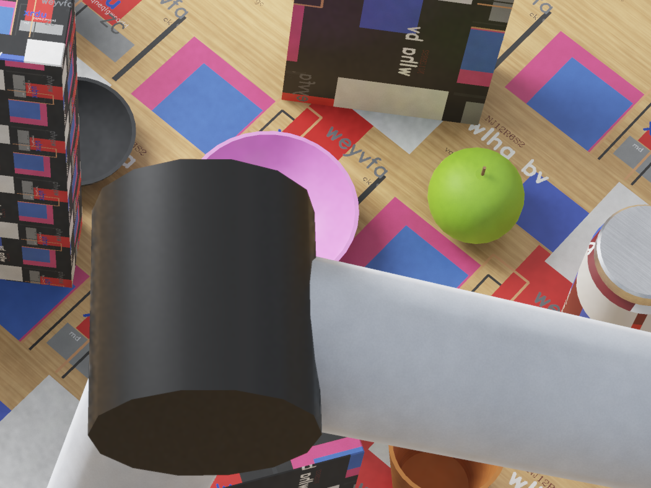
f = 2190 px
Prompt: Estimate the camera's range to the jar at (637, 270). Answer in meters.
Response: 1.512

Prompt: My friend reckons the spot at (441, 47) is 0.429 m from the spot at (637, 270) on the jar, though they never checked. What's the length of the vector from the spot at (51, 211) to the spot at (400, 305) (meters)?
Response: 0.641

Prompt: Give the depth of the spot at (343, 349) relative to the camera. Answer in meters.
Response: 0.895

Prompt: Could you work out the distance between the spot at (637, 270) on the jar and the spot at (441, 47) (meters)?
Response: 0.234

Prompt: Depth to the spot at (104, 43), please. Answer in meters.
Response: 1.718

